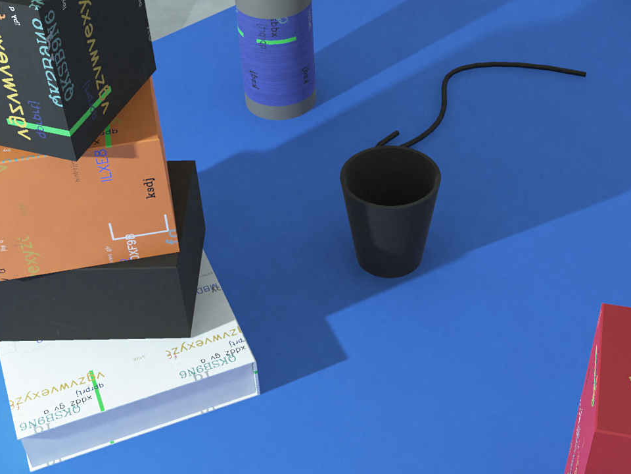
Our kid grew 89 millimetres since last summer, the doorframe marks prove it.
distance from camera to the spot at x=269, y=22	826 millimetres
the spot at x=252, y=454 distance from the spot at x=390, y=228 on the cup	183 millimetres
